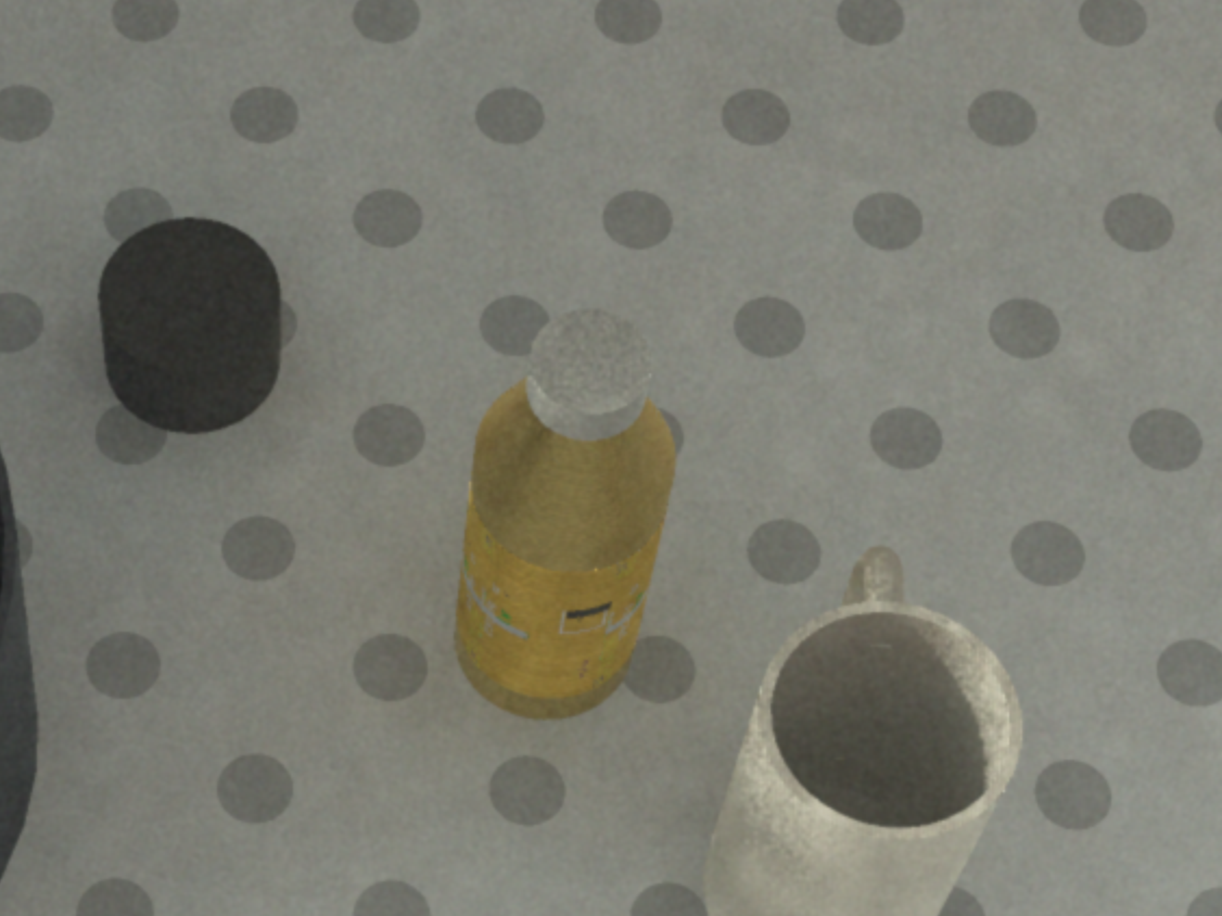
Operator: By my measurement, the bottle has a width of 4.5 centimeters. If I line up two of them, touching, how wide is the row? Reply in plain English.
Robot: It works out to 9 centimeters.
